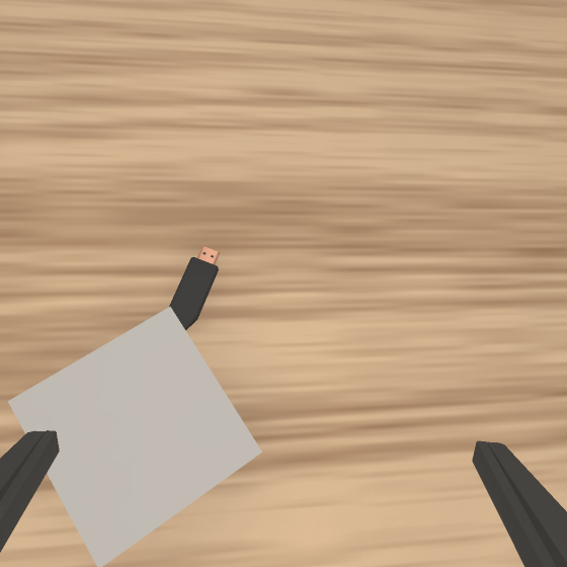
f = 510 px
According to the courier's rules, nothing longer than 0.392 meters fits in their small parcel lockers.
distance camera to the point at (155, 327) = 0.159 meters.
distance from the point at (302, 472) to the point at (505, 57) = 0.248 meters.
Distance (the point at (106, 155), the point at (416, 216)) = 0.149 meters.
